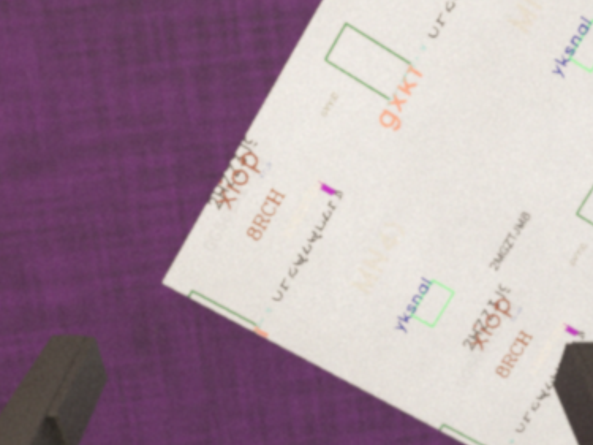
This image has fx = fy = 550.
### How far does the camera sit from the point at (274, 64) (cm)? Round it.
22

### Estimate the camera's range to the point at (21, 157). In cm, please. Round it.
22

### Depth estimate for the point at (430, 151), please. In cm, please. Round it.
23

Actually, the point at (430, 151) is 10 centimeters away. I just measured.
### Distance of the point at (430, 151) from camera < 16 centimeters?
yes

